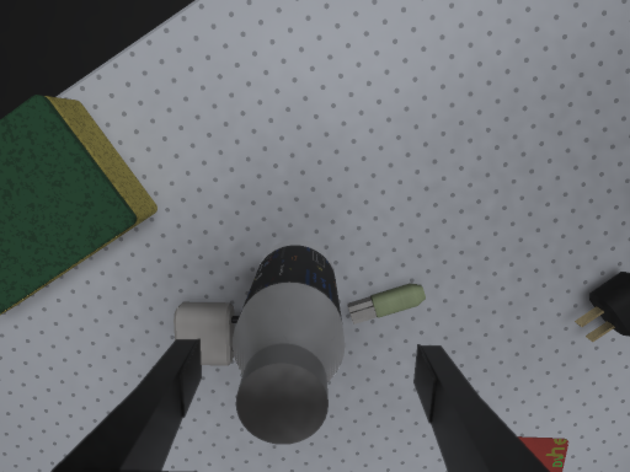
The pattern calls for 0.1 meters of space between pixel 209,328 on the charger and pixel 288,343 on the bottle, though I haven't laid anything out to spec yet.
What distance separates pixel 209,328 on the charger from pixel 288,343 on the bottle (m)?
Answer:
0.113
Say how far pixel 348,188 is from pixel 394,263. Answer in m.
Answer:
0.054
